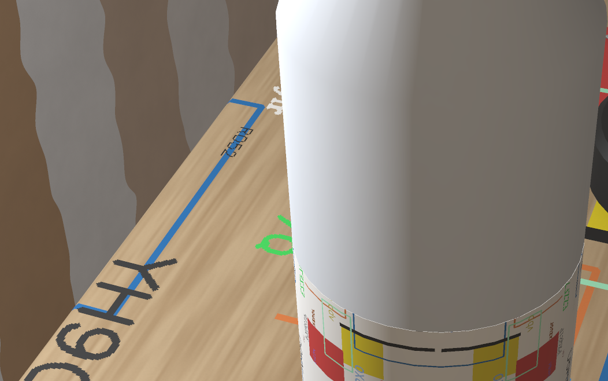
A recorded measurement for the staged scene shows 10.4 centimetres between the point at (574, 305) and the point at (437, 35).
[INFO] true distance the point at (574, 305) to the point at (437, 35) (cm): 10.4
